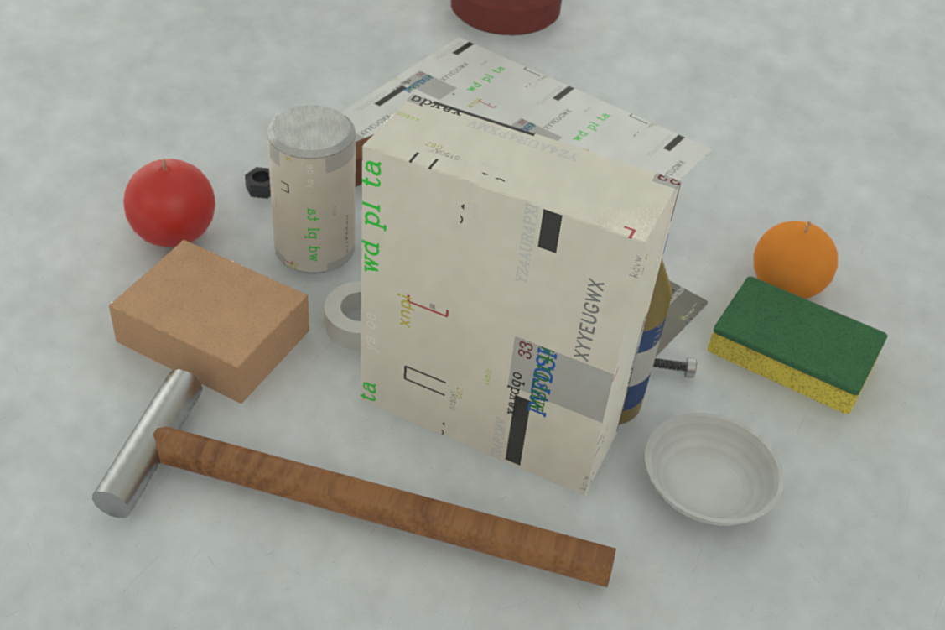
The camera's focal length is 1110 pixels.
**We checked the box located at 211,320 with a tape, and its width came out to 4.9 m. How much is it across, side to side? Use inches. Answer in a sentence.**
That 4.9 m doesn't fit this picture. I'd estimate 4.9 in.

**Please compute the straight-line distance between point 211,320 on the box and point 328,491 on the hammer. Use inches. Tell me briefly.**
Somewhere around 6.5 in.

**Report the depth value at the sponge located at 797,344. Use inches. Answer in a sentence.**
The depth is 32.3 in.

